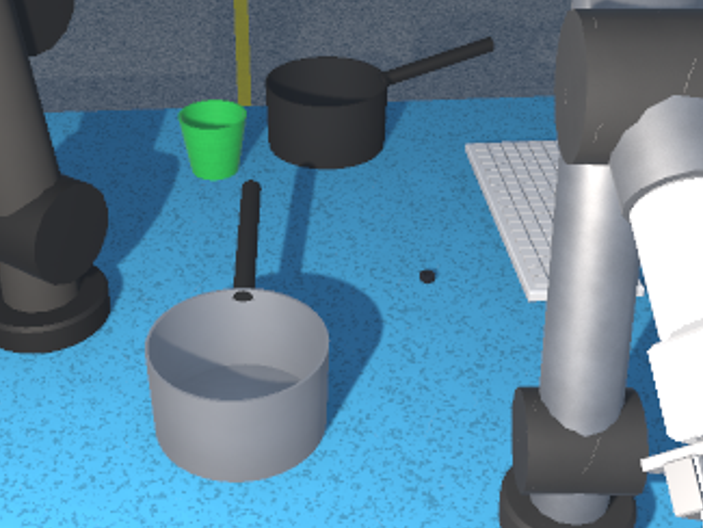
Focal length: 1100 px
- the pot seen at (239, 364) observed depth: 1.137m
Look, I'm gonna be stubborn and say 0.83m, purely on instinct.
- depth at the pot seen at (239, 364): 1.137m
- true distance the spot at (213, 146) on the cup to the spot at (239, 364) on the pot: 0.389m
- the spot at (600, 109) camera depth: 0.562m
